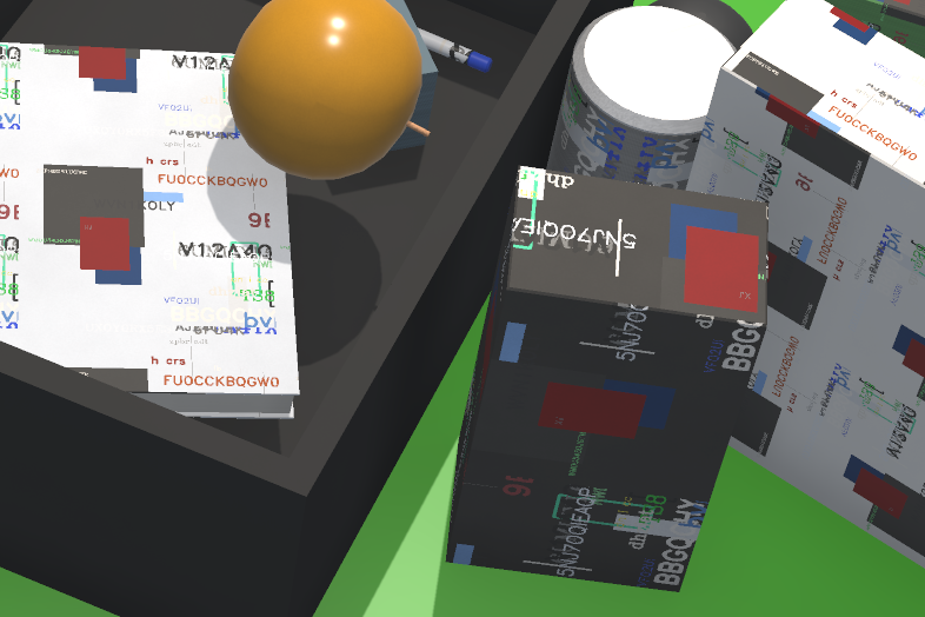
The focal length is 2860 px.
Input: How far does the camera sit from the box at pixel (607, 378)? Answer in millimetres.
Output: 1049 millimeters
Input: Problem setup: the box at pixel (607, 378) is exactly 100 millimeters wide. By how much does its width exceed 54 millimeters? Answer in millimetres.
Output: 46 millimeters
